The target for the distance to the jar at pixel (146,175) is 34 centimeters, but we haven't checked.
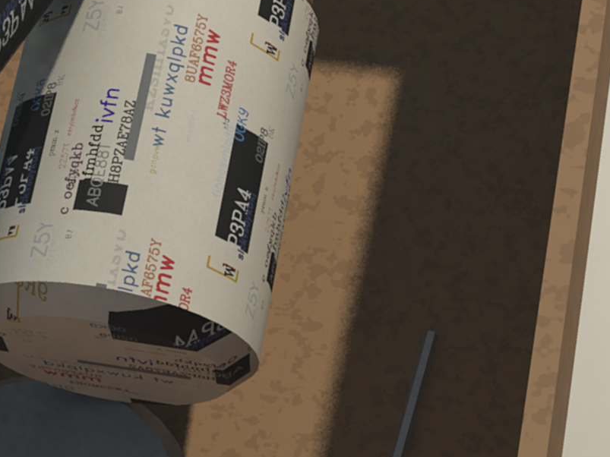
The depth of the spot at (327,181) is 55 centimeters.
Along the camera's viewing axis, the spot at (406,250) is 53 centimeters out.
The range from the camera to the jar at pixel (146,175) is 43 centimeters.
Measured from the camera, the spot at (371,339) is 52 centimeters away.
